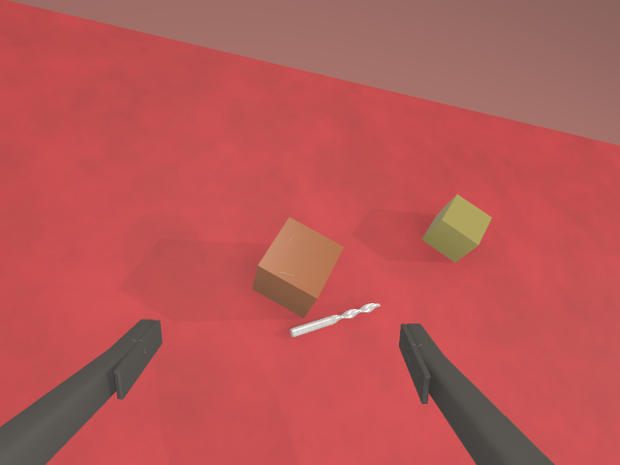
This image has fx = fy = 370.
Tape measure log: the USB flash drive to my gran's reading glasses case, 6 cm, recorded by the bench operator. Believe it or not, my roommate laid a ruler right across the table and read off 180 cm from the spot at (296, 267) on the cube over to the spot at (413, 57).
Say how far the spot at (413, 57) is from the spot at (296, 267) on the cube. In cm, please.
180 cm
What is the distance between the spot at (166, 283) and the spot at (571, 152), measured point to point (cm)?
roughly 45 cm
